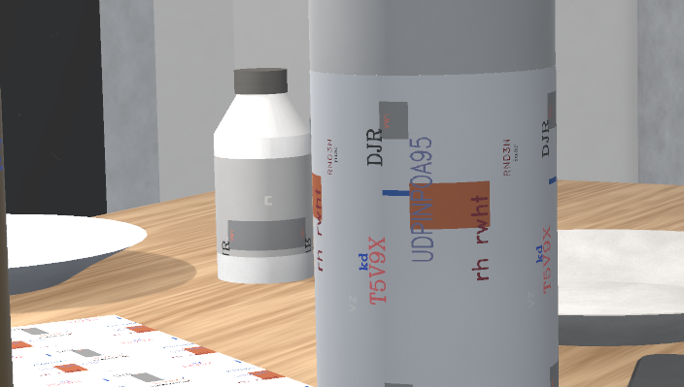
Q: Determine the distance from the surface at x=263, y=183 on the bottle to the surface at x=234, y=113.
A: 4.4 cm.
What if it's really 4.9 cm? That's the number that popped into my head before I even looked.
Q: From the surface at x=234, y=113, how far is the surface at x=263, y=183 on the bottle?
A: 4.4 cm.
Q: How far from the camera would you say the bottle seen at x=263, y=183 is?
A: 111 cm.
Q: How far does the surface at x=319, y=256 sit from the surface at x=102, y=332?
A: 39.1 cm.
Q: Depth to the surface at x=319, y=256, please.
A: 61.5 cm.
